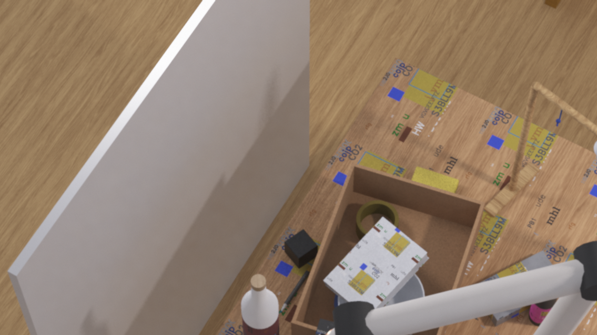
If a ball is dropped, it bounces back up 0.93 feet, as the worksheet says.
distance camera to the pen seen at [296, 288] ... 12 feet
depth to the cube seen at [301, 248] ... 12 feet
